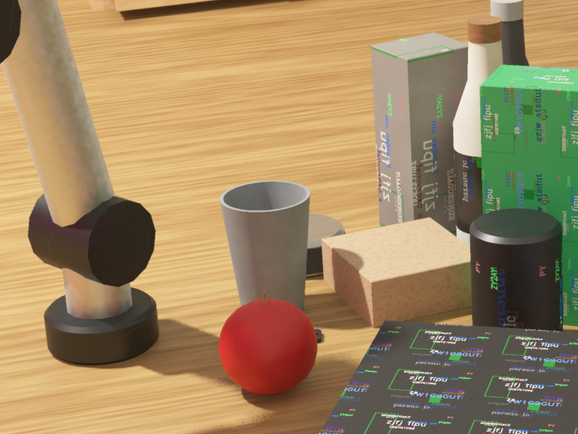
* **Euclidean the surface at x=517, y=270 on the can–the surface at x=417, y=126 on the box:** 0.26 m
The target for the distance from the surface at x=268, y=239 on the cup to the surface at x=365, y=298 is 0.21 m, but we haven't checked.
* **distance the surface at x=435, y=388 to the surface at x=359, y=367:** 0.07 m
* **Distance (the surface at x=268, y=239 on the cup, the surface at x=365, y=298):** 0.1 m
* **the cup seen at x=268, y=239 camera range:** 1.51 m
